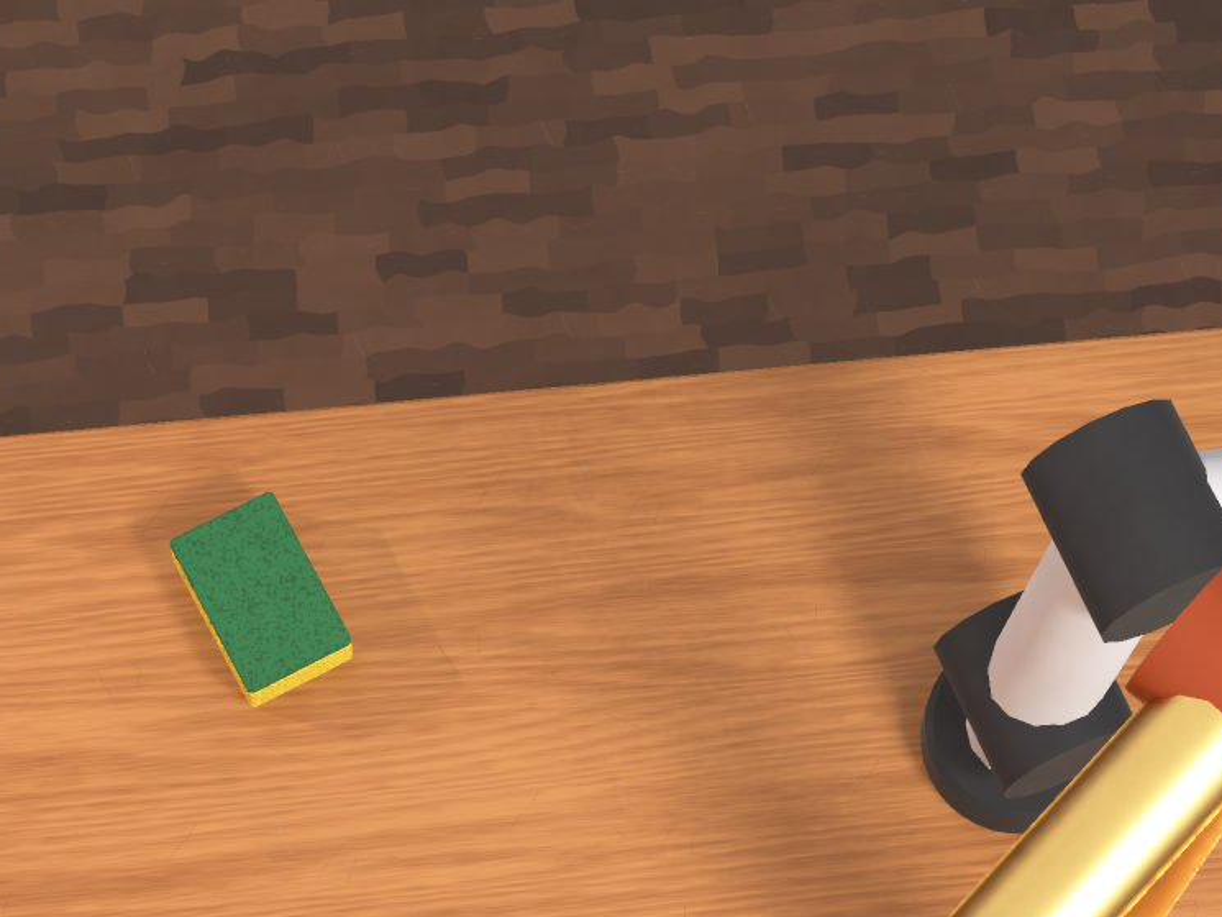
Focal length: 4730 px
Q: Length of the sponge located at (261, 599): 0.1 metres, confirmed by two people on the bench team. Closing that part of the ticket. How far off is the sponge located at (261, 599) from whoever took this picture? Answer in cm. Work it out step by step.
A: True size = 10.0 cm (given)
Edge pixels: (218, 516), (305, 681)
Size in the image = √((305 − 218)² + (681 − 516)²) = 187 px
Distance = focal length × true size / size in the image = 4730 × 10.0 / 187 = 252.9 cm
